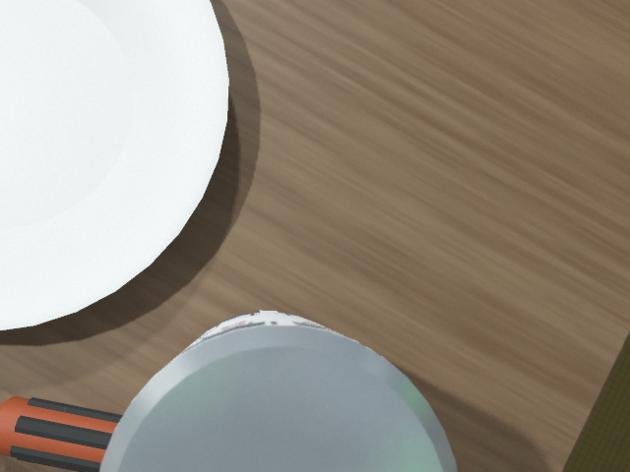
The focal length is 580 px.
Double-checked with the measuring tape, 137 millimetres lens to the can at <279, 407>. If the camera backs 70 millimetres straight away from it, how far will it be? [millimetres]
207 millimetres
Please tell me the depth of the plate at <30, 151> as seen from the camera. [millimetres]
260 millimetres
